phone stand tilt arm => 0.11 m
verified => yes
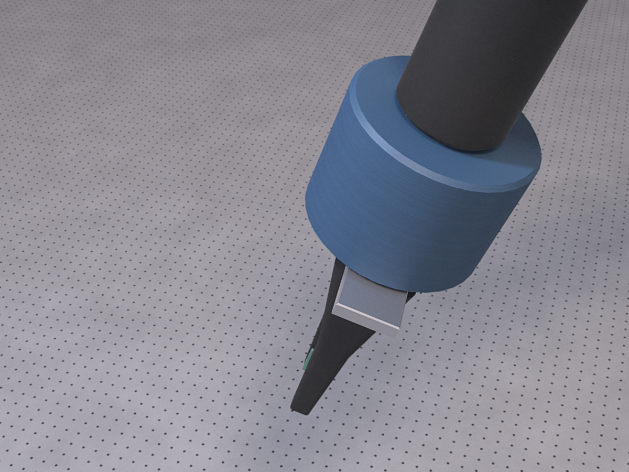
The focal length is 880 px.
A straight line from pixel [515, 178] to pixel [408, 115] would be 0.04 m long.
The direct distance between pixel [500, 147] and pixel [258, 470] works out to 0.59 m.
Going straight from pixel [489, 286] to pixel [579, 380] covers 0.16 m.
